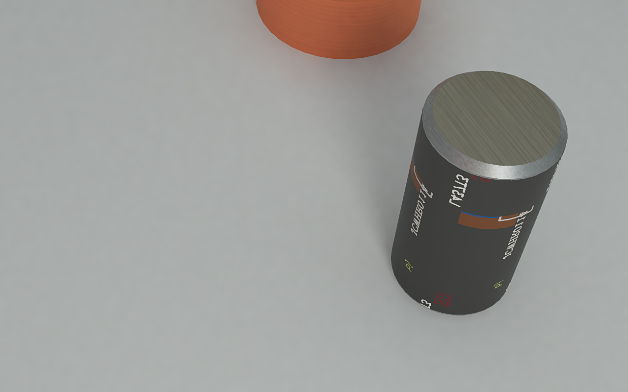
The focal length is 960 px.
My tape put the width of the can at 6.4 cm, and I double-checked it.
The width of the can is 6.4 cm.
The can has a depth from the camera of 41.9 cm.
